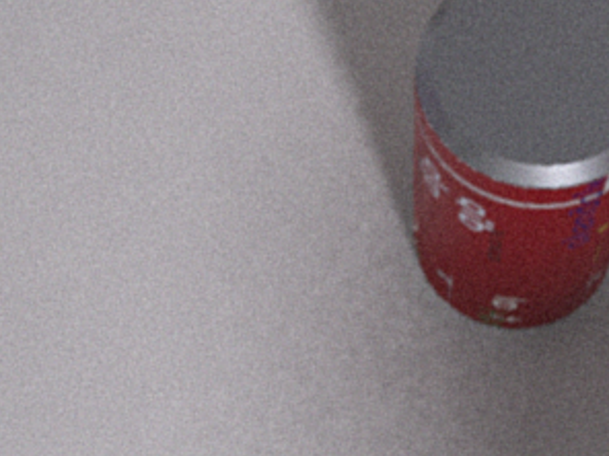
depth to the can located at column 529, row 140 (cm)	37.1
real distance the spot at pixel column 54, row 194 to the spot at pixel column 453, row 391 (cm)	14.9
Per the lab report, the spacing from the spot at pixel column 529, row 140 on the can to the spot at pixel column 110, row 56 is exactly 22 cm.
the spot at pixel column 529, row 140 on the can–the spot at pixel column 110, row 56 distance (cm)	22
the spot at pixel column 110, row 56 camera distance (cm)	57.1
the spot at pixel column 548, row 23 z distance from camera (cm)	41.5
